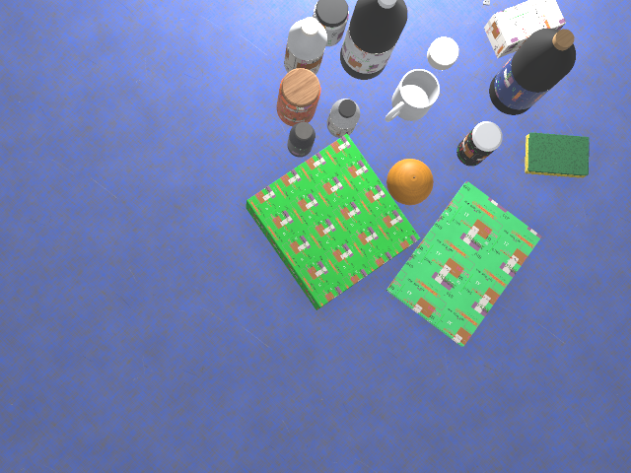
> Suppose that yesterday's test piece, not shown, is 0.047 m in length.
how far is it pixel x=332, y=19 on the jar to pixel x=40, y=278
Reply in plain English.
Looks like 0.68 m.
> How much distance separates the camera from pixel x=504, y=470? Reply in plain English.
Maybe 1.84 m.
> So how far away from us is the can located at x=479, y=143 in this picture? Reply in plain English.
I'd say 1.78 m.
